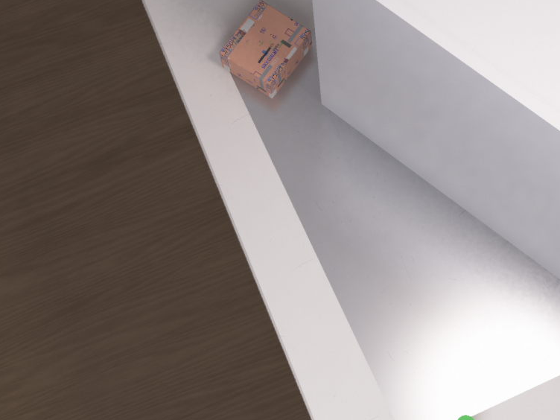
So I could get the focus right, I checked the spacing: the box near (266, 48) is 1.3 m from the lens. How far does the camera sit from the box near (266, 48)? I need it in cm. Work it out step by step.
Depth = 130.0 cm (from the question)
There's nothing to calculate: the depth is 130.0 cm.
